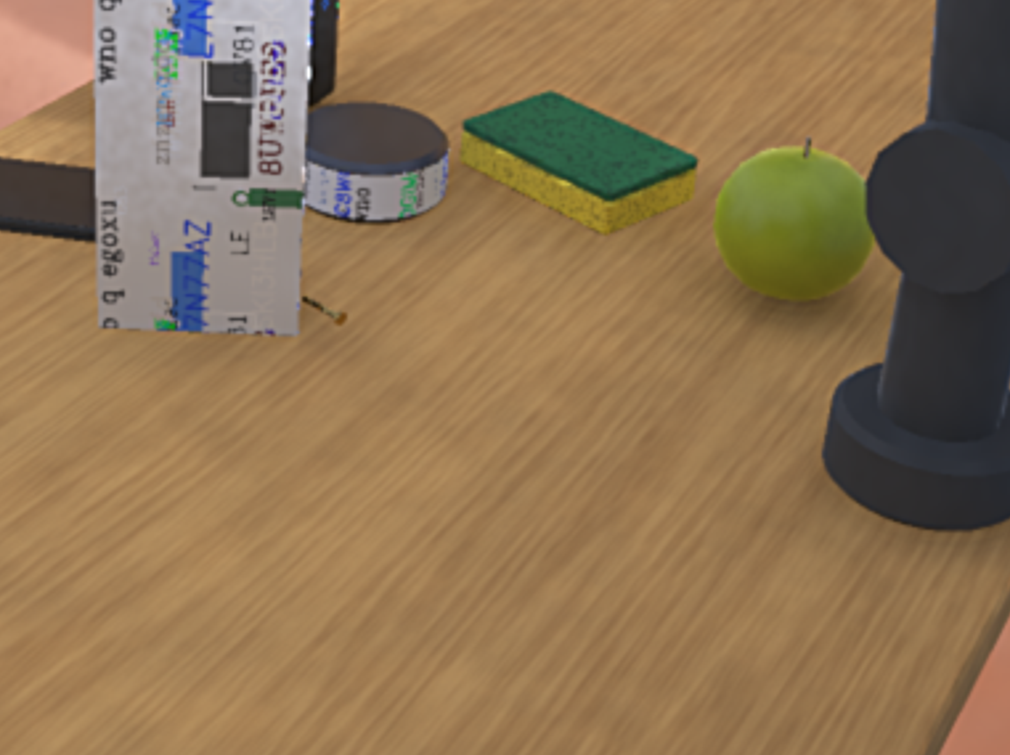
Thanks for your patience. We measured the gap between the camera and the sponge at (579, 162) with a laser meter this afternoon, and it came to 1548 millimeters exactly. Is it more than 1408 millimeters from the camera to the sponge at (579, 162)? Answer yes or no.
yes

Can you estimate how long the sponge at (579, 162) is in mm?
about 165 millimeters

